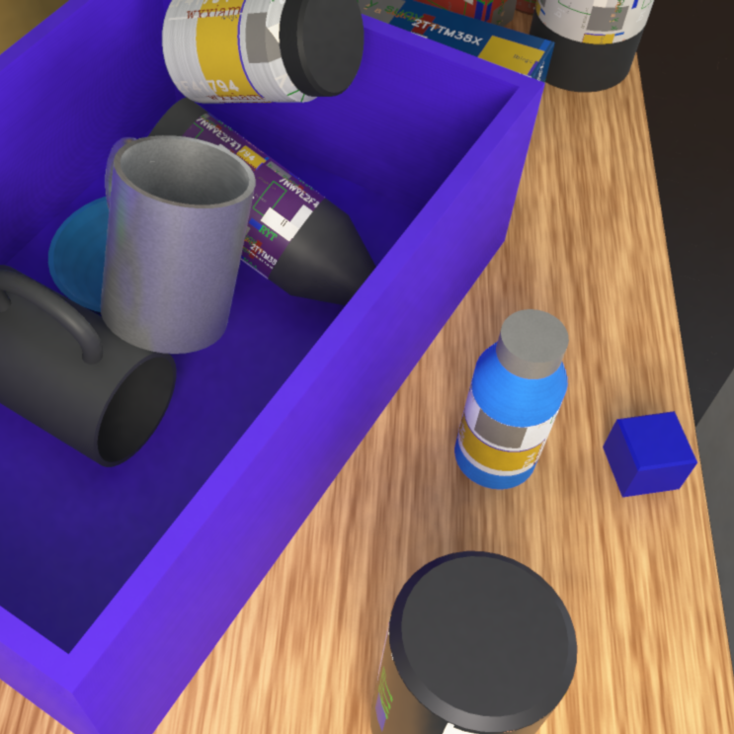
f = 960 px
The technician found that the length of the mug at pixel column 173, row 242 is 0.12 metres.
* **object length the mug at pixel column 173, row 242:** 0.12 metres
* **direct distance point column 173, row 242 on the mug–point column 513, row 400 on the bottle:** 0.19 metres
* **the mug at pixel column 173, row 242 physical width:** 0.07 metres
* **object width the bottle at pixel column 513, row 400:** 0.05 metres
